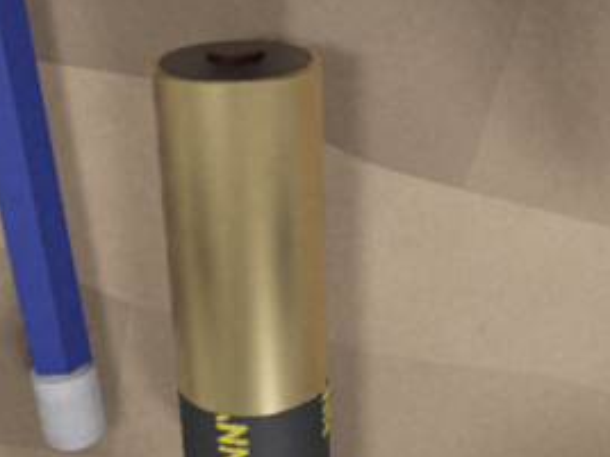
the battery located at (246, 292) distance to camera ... 127mm
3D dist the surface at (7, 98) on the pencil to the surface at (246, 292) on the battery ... 40mm
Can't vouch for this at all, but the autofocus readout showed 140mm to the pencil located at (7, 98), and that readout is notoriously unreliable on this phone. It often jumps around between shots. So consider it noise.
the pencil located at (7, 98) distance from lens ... 133mm
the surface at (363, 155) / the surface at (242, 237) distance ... 25mm
